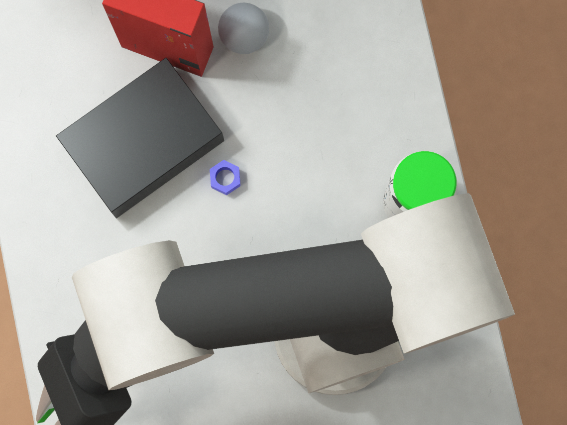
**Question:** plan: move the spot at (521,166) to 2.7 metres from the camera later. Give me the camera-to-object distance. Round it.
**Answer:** 2.4 metres.

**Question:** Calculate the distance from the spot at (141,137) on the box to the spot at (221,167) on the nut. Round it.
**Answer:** 0.1 metres.

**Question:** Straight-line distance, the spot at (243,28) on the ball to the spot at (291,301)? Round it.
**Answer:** 0.4 metres.

